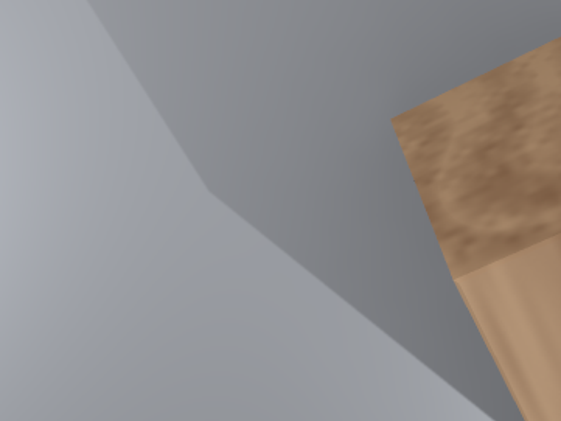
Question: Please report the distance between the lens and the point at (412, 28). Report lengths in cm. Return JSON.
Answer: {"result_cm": 15}

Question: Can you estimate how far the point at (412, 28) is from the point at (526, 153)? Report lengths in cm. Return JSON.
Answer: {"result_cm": 4}

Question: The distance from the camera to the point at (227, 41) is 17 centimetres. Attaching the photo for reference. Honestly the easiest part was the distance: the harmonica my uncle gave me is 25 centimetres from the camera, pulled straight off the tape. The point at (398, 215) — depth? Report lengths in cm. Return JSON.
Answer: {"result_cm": 19}

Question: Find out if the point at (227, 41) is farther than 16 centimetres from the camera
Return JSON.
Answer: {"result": true}

